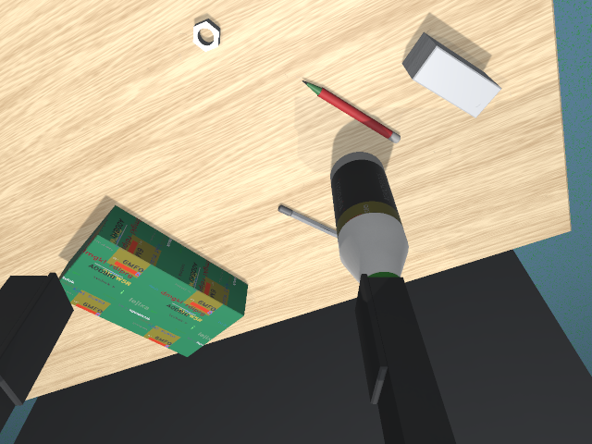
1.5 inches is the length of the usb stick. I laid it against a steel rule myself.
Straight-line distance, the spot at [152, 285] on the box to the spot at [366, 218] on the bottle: 10 inches.
